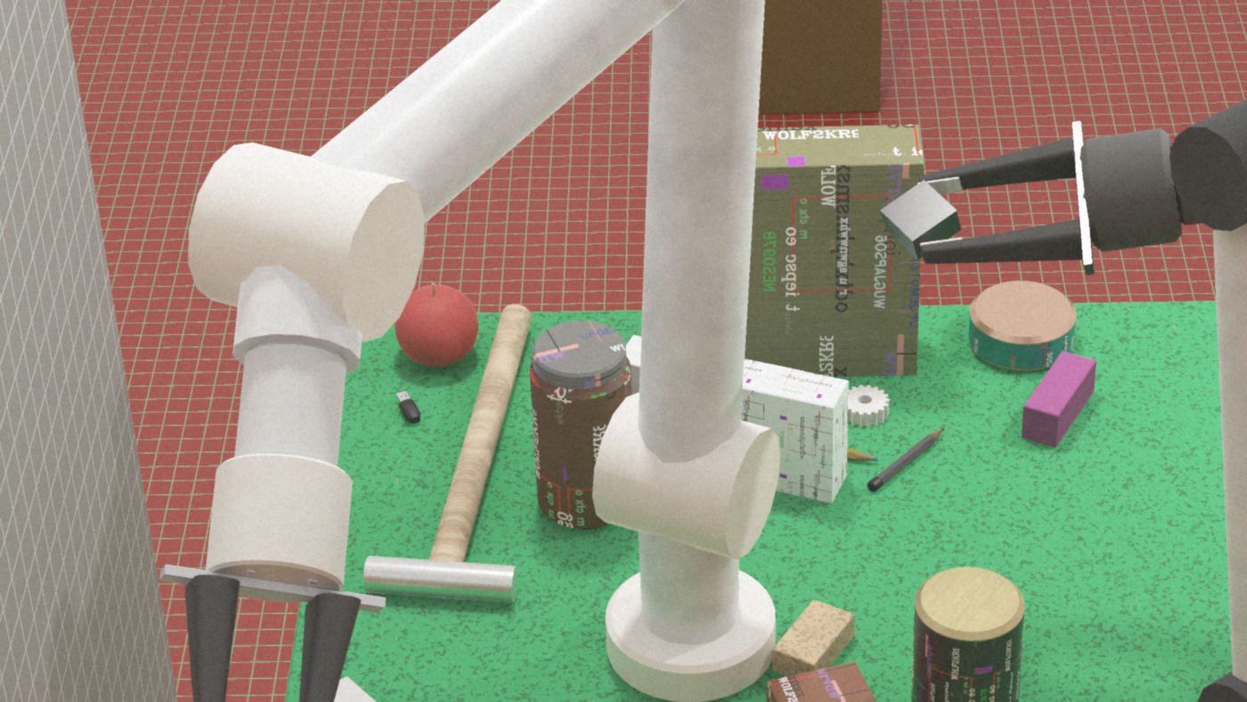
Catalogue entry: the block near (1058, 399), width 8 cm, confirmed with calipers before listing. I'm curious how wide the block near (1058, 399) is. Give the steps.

True span ≈ 8.0 cm (from the question)
There's nothing to calculate: the width is 8.0 cm.
